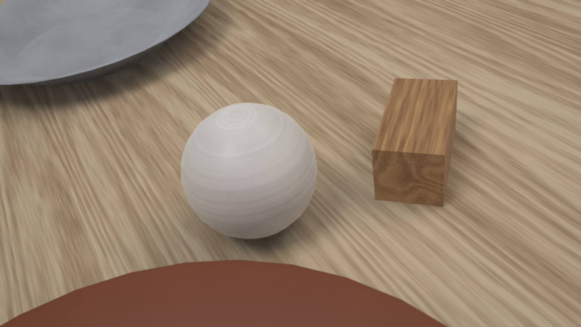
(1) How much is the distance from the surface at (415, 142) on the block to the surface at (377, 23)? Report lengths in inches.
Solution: 6.9 inches
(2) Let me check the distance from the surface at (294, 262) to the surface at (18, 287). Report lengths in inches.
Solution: 4.6 inches
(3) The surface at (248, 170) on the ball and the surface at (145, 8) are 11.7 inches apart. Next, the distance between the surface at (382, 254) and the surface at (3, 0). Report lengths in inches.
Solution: 18.9 inches
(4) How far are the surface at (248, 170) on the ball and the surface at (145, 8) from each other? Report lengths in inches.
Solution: 11.7 inches
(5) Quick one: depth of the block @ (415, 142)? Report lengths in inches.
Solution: 9 inches
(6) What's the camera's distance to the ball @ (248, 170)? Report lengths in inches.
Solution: 8 inches
